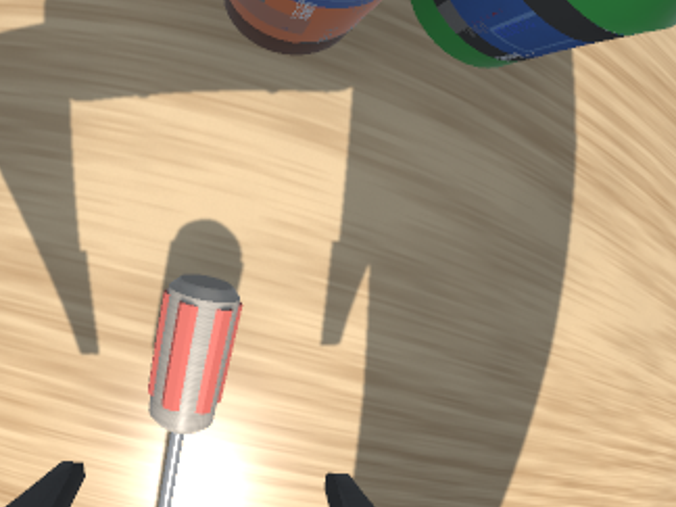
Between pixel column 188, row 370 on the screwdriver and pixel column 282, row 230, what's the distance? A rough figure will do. about 5 cm
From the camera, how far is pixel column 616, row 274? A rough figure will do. about 19 cm
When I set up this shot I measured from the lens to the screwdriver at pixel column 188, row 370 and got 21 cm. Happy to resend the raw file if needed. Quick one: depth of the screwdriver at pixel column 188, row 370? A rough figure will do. 21 cm
